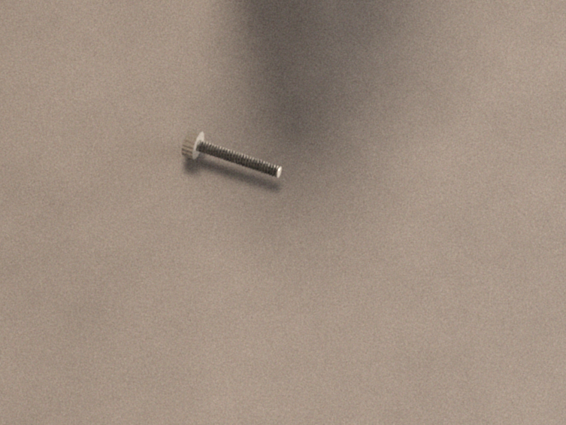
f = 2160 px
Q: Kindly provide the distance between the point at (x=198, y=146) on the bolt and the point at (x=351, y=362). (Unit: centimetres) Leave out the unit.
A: 9.2
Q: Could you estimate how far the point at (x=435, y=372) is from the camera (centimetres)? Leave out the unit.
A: 66
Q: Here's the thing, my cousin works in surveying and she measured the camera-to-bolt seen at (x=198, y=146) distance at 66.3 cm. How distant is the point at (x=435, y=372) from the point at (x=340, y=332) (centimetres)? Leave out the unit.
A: 3
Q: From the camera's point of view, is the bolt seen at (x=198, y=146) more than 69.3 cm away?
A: no
